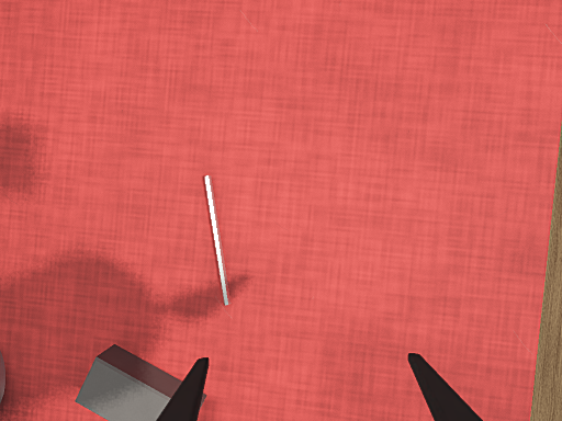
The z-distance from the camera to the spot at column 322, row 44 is 243 mm.
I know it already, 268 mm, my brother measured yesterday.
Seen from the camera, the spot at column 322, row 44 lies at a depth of 268 mm.
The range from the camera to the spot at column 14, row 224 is 291 mm.
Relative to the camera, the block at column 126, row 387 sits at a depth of 256 mm.
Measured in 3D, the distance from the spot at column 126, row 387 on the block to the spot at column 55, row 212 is 139 mm.
